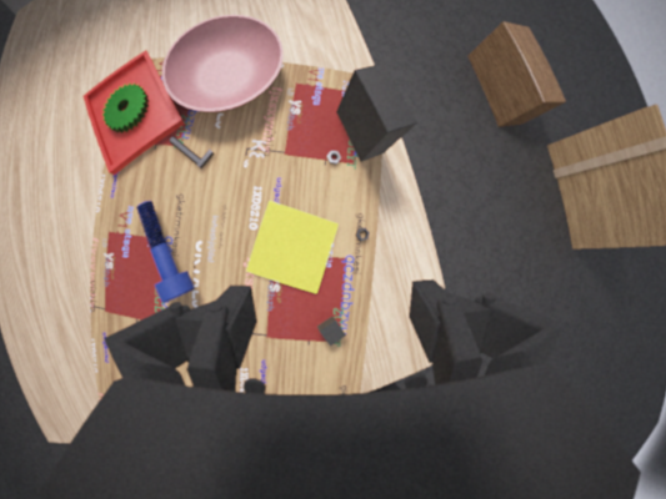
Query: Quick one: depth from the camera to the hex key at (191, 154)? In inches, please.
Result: About 10.8 inches.
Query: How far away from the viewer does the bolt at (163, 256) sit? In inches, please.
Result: About 9.9 inches.
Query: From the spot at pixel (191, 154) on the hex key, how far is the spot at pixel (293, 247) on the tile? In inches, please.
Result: About 5.8 inches.
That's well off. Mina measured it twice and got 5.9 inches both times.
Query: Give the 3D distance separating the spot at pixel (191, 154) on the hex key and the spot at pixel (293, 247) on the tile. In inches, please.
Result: 5.9 inches.
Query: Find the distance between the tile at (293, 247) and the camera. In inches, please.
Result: About 11.9 inches.
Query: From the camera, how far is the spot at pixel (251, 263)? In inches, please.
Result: About 11.6 inches.
